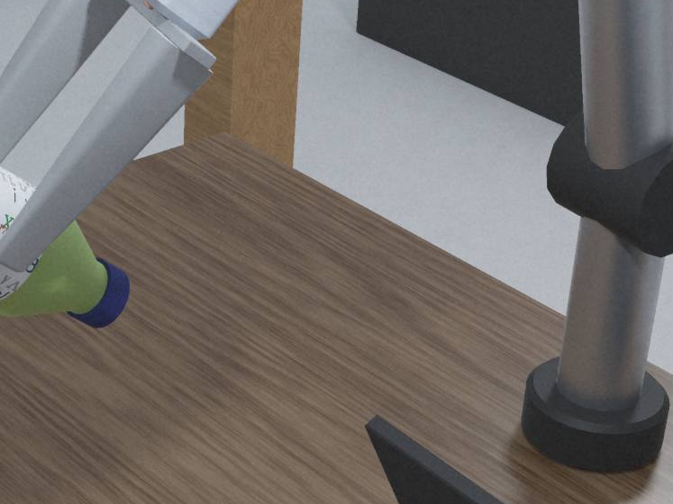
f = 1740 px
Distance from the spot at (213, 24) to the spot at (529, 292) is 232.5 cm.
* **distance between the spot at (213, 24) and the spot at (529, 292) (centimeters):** 232.5
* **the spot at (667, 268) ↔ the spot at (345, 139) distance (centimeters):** 73.3
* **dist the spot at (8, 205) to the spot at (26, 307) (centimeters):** 5.1
